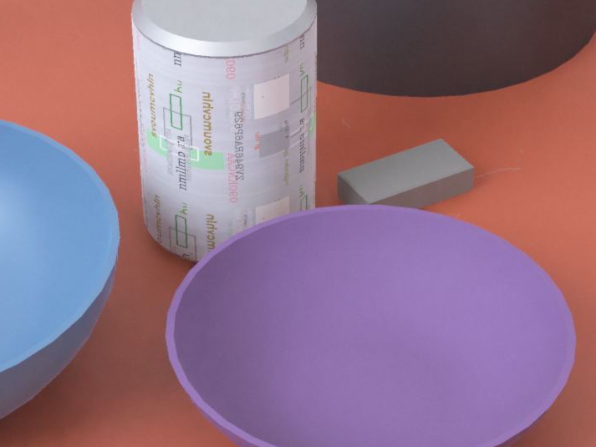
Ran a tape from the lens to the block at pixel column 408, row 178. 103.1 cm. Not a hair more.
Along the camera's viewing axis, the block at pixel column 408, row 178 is 103.1 cm out.
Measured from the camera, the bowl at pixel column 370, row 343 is 93.7 cm away.
